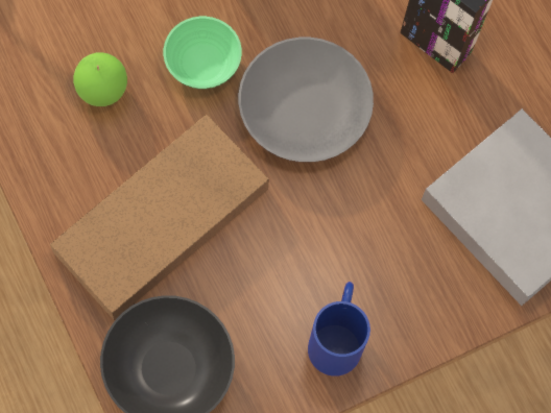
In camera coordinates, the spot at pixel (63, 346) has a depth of 8.4 feet.
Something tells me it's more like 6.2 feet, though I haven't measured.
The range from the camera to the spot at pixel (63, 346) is 8.4 feet.
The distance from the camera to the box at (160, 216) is 5.8 feet.
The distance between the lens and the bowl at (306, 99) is 6.1 feet.
